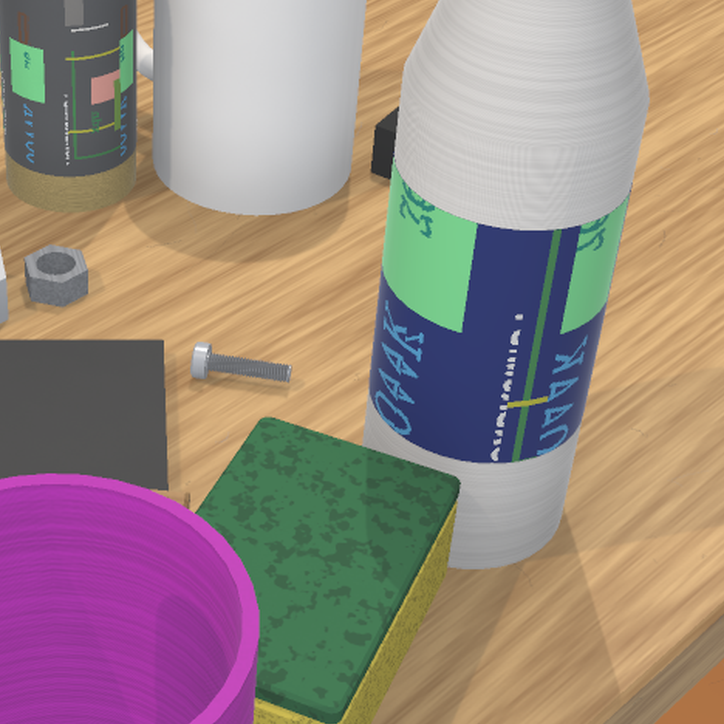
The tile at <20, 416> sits 52.2 cm from the camera.
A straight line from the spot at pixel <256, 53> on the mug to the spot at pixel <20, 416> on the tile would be 15.1 cm long.
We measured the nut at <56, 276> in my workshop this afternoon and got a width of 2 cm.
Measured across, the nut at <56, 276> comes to 2 cm.
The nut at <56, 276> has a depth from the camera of 56.8 cm.
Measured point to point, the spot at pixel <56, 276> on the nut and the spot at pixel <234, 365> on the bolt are 7 cm apart.
